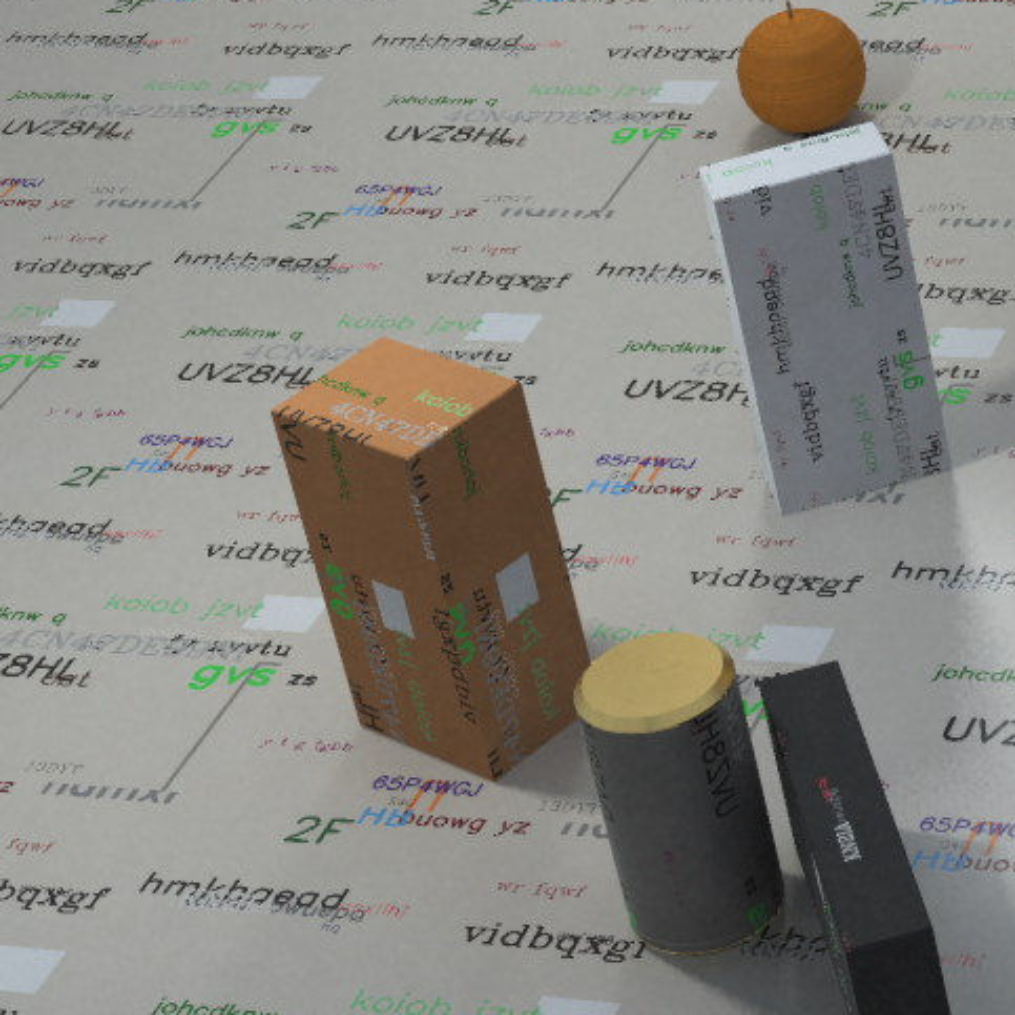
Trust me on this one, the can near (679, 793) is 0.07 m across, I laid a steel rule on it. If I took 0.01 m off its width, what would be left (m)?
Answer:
0.06
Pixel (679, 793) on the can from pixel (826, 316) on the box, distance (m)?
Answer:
0.38
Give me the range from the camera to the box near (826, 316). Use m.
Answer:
2.11
